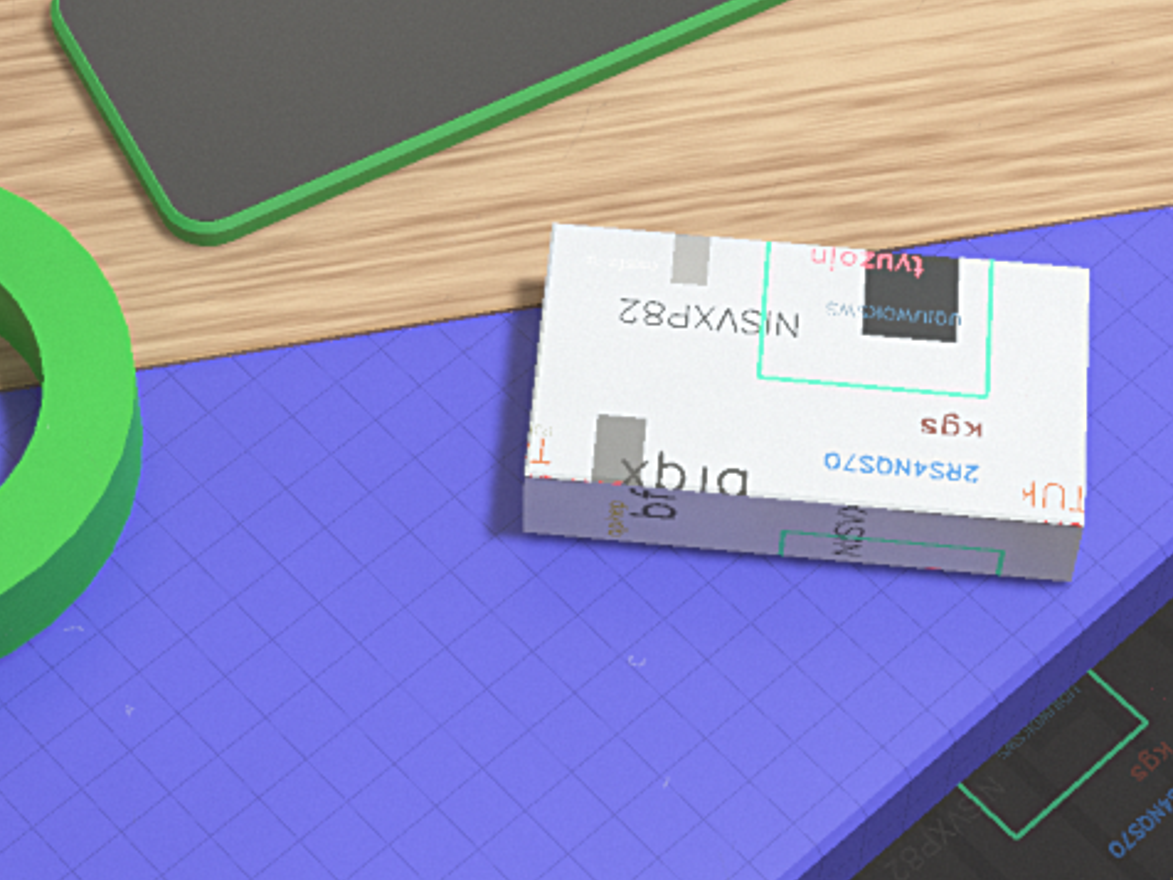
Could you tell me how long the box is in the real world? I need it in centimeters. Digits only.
11

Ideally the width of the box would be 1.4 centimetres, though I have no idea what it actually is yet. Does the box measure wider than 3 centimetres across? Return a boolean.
True

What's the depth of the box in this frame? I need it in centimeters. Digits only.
83.7

